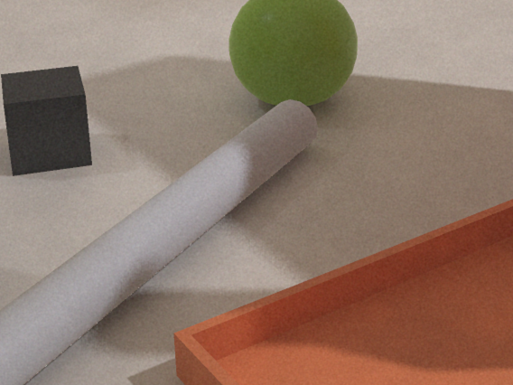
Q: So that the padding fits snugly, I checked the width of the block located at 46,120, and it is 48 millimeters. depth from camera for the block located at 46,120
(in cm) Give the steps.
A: Real span: about 4.8 cm (your figure)
Endpoints: (6, 125), (87, 115)
Span in the image = sqrt((87 - 6)^2 + (125 - 115)^2) = 82 px
Focal length: about 1060 px
Depth = focal length * real span / span in the image = 1060 * 4.8 / 82 = 62.0 cm
